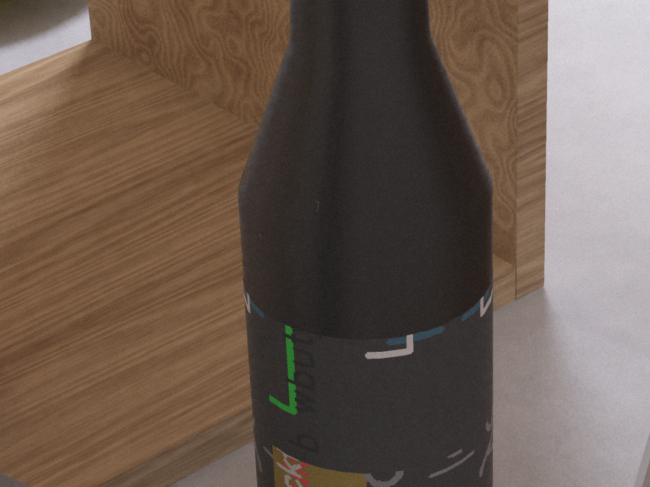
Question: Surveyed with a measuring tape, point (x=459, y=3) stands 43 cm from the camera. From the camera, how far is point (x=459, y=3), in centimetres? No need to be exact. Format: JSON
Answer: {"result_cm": 43}

